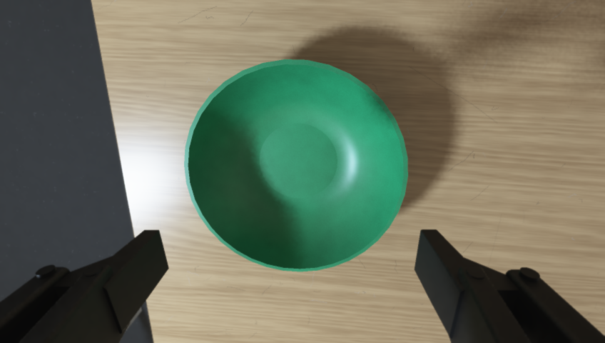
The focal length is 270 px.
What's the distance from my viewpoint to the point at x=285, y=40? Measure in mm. 210
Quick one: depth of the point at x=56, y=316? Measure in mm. 66
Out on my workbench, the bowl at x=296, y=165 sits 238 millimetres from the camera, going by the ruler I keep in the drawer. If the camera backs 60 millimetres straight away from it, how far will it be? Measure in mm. 298
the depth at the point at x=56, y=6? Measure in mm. 962
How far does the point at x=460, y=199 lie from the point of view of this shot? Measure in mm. 243
